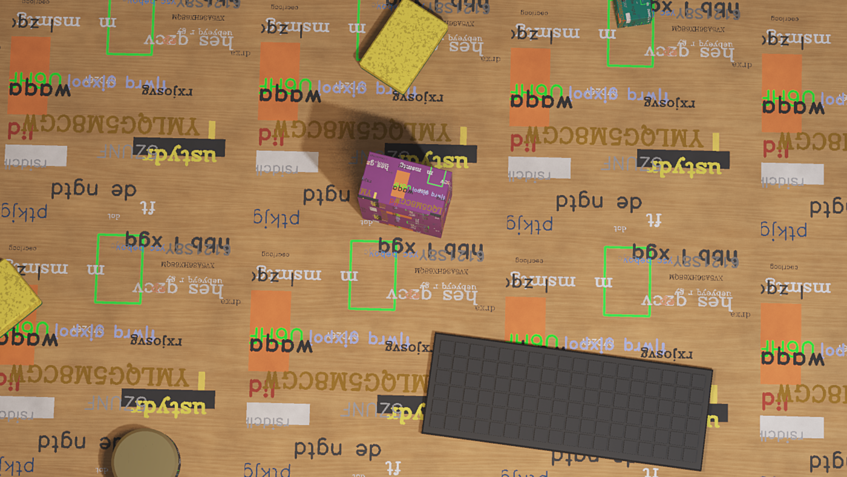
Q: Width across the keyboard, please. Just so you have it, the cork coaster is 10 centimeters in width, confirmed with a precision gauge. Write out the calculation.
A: Distance from the camera: about 291.0 cm
Opposite edges: (561, 452), (574, 351)
Apparent span = sqrt((574 - 561)^2 + (452 - 351)^2) = 102 px
Focal length: about 2290 px
True span = distance from the camera * apparent span / focal length = 291.0 * 102 / 2290 = 13.0 cm
